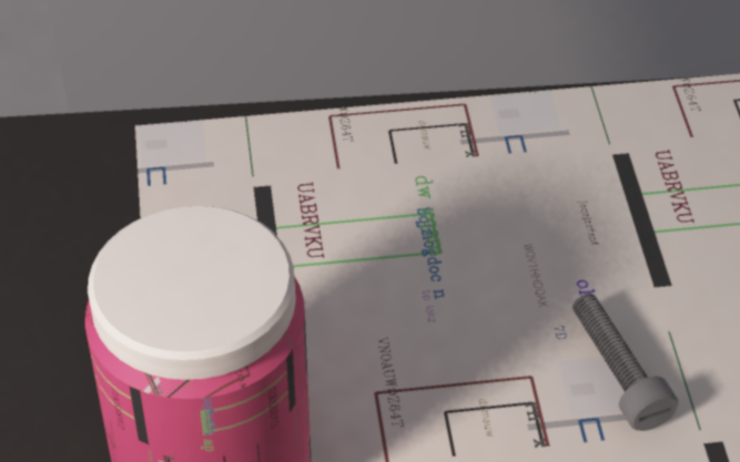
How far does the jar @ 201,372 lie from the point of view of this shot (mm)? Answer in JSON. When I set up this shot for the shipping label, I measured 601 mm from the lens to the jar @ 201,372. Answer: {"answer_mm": 601}
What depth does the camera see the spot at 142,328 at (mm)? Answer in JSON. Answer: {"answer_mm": 602}
